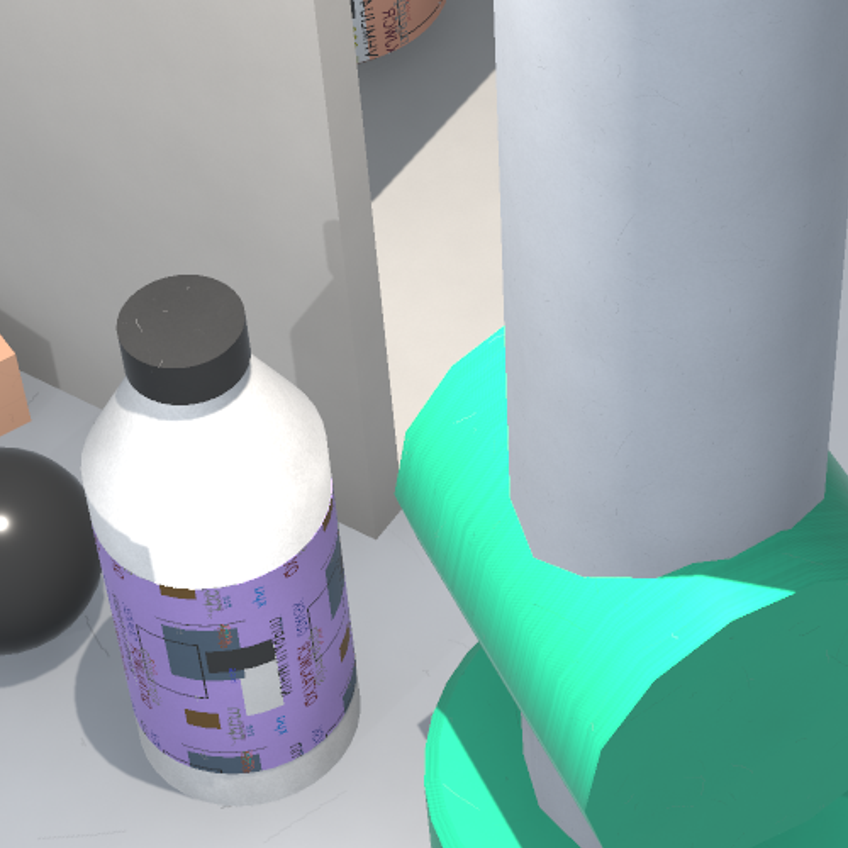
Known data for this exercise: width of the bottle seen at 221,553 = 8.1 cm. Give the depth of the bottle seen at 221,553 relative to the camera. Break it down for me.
Real size = 8.1 cm (given)
Endpoints: (101, 563), (337, 515)
Apparent size = √((337 − 101)² + (563 − 515)²) = 241 px
Focal length ≈ 2960 px
Distance = focal length × real size / apparent size = 2960 × 8.1 / 241 = 99.5 cm
